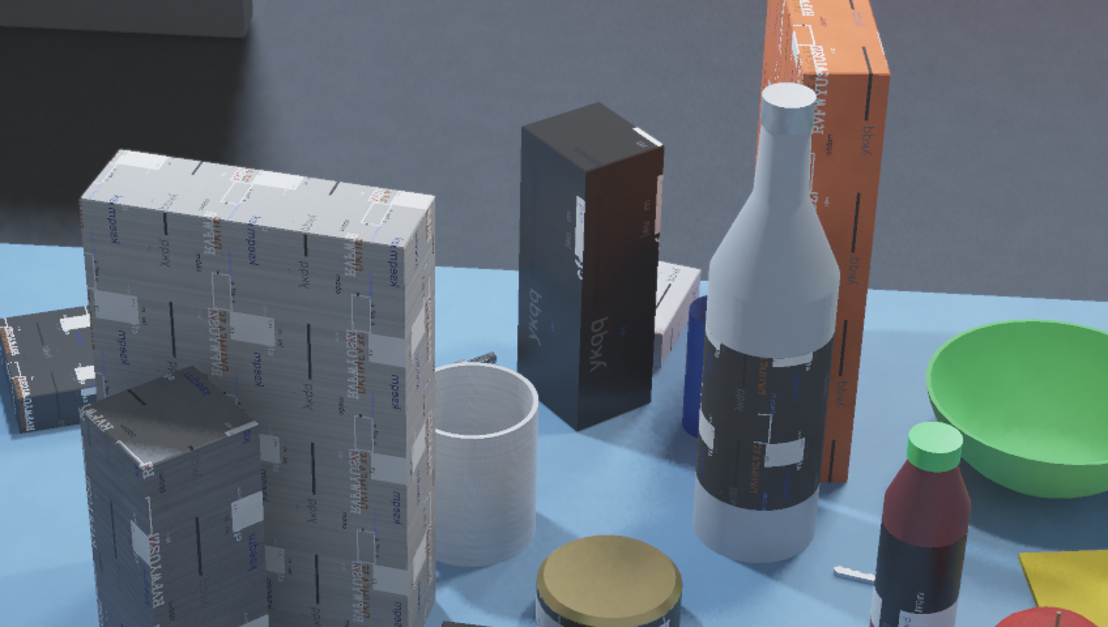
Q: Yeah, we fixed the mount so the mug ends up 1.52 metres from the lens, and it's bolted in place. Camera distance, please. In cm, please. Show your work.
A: Depth = 152.0 cm (as stated)
There's nothing to calculate: the depth is 152.0 cm.
